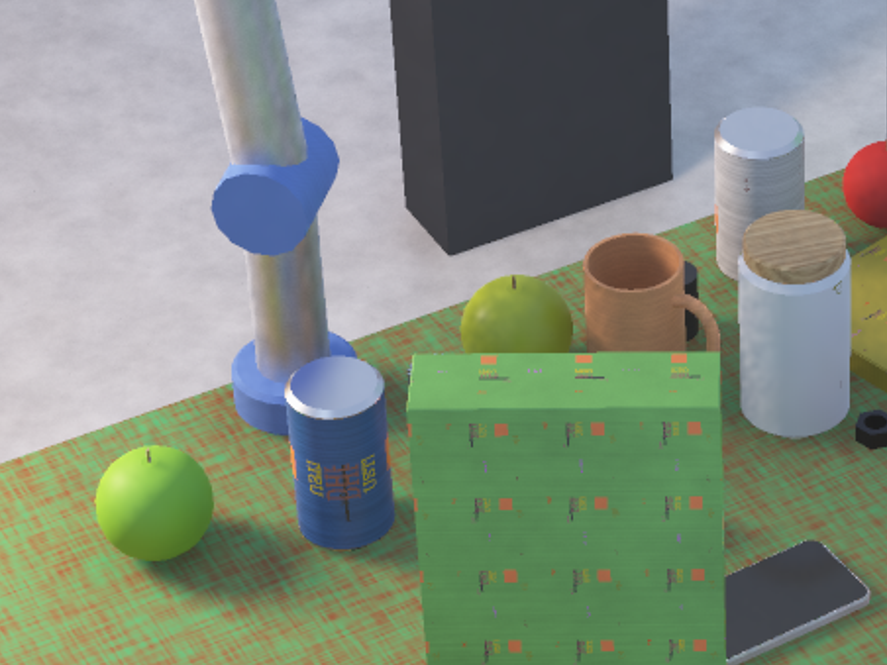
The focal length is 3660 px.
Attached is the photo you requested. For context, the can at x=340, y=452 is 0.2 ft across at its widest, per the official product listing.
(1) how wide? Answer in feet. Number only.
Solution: 0.2
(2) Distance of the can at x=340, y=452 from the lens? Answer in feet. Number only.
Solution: 7.6
